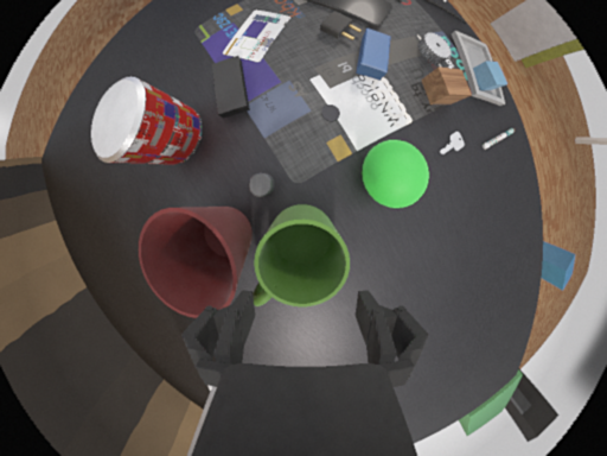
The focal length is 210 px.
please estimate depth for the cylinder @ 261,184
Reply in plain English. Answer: The camera sees the cylinder @ 261,184 at a depth of 19.8 centimeters.
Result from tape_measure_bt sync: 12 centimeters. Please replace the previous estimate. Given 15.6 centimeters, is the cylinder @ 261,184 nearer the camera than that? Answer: Yep.
